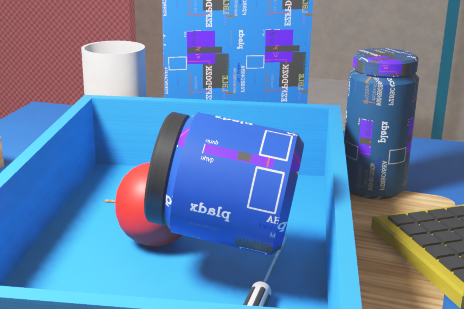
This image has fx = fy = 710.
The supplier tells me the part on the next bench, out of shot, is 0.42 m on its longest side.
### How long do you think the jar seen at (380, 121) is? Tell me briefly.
It measures roughly 0.14 m.

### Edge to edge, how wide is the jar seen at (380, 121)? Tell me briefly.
Just about 0.061 m.

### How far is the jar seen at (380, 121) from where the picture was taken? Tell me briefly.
Close to 0.64 m.

